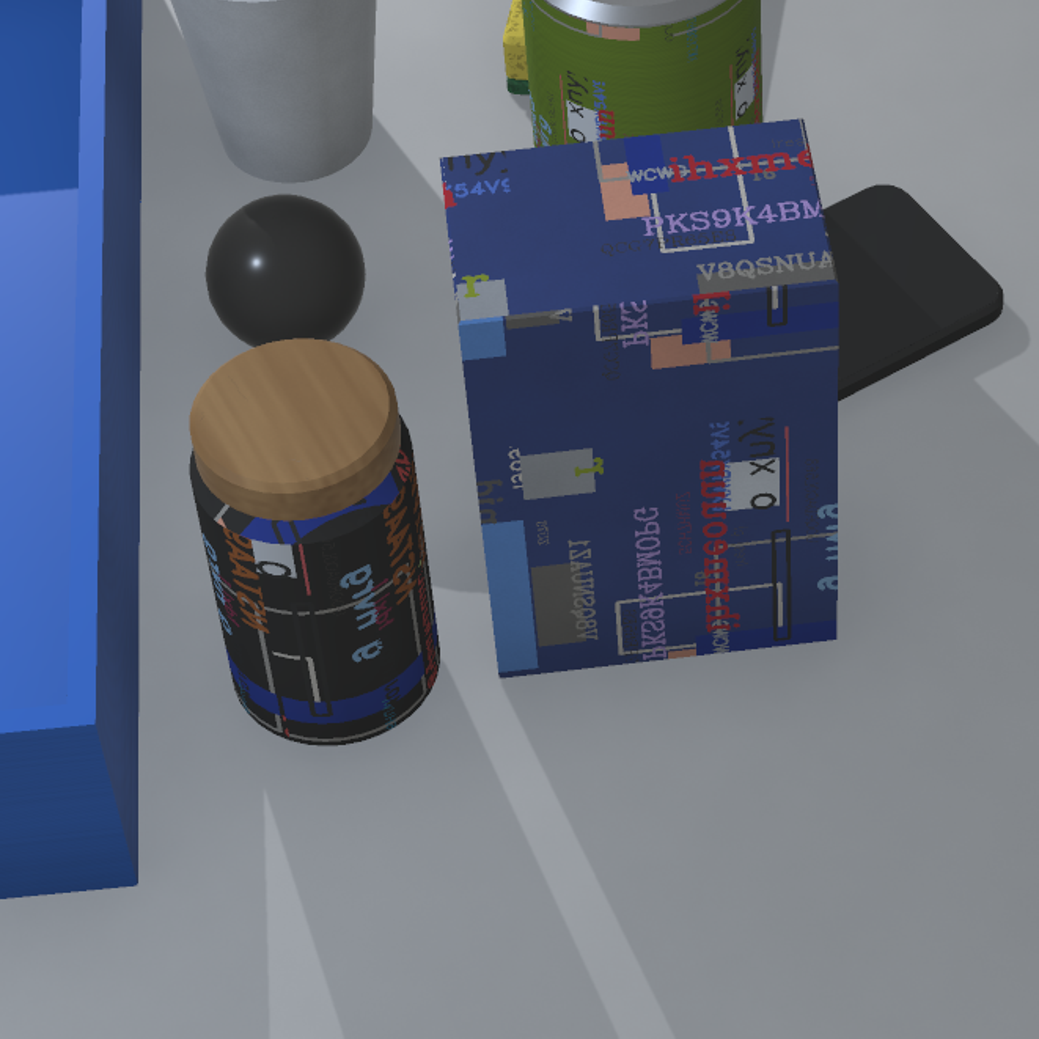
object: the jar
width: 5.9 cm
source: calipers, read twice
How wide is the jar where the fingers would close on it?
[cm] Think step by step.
Physical size = 5.9 cm, as given
Answer: 5.9 cm
